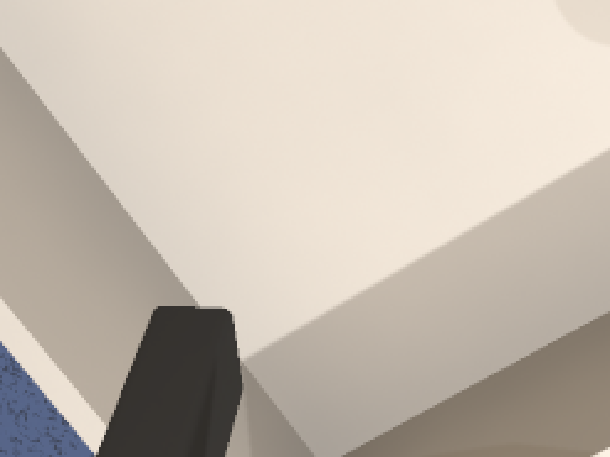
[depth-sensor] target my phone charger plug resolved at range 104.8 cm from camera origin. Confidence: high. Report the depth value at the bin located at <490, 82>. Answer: roughly 24.5 cm
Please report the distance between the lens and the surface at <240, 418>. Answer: roughly 26.9 cm
